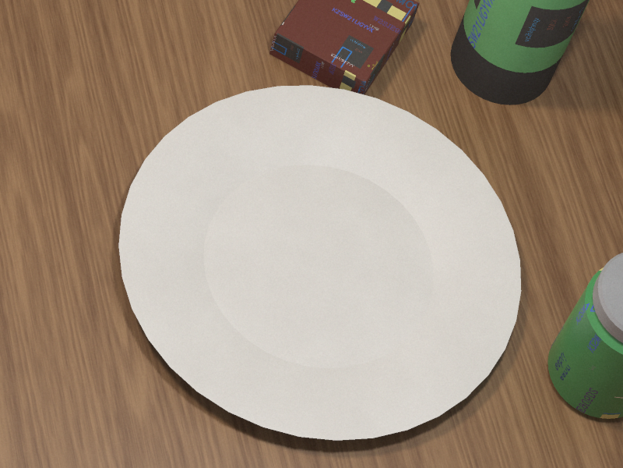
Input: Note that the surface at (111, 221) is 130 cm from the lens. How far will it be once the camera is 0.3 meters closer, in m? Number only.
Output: 1
